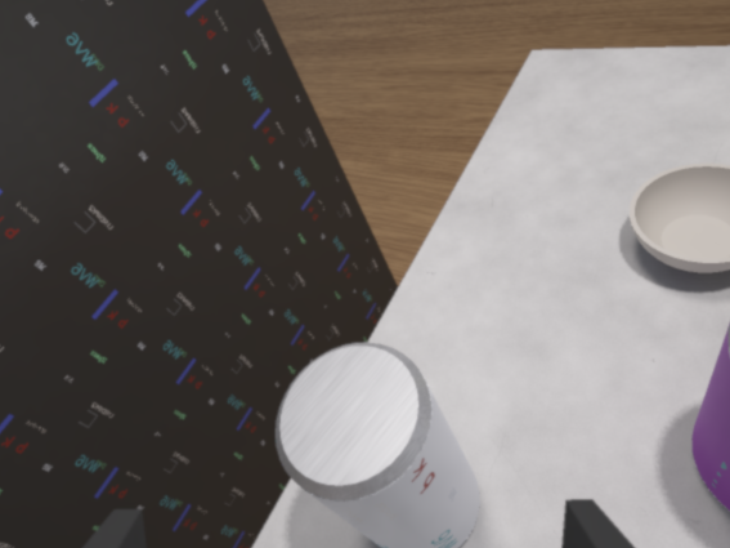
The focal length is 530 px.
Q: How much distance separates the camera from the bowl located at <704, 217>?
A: 345 millimeters
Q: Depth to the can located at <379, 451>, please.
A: 194 millimeters
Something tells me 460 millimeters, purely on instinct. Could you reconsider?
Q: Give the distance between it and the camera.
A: 194 millimeters
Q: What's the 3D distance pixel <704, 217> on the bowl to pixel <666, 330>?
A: 88 millimeters
